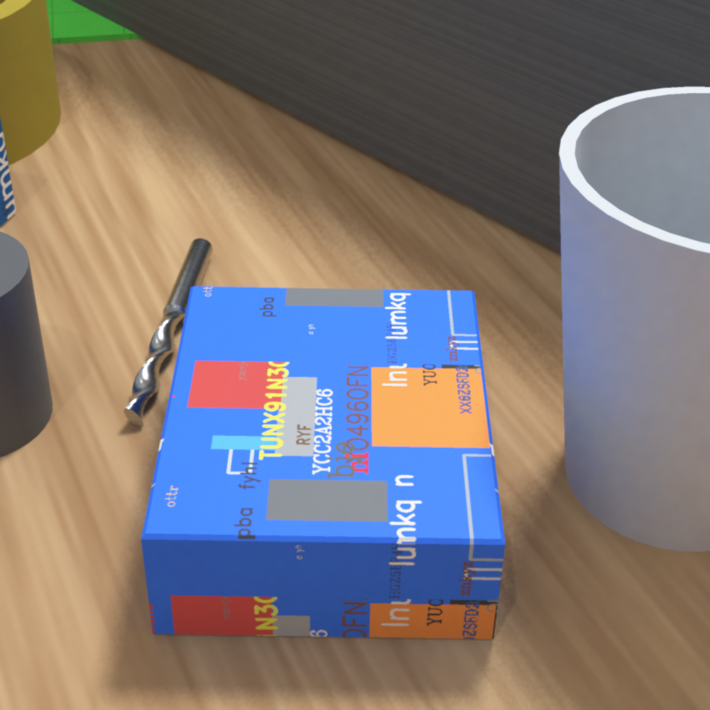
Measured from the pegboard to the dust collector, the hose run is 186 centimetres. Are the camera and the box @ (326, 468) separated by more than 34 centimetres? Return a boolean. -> false
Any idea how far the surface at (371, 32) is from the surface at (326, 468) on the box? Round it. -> about 19 centimetres
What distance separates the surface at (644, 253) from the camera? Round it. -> about 23 centimetres
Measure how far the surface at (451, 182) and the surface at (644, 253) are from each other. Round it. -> about 17 centimetres
